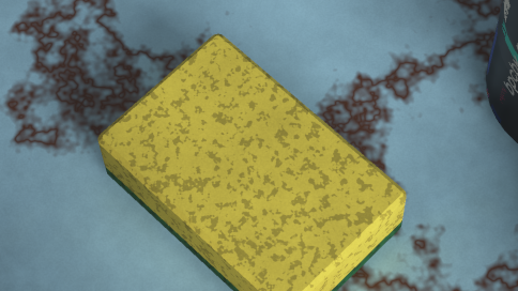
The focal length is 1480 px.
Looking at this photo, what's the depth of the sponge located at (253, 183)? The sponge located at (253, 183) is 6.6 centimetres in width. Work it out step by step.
Real size ≈ 6.6 cm (given)
Opposite edges: (188, 247), (313, 113)
Size in the image = √((313 − 188)² + (247 − 113)²) = 183 px
Distance = focal length × real size ÷ size in the image = 1480 × 6.6 ÷ 183 = 53.4 cm
